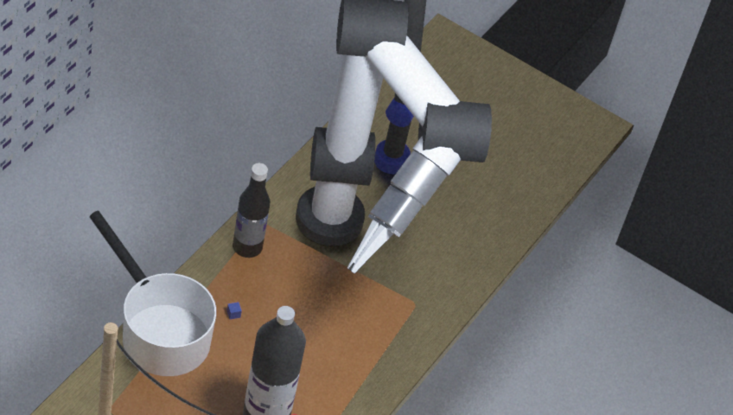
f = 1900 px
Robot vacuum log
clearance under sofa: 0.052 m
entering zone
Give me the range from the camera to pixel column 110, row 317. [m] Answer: 4.68 m.
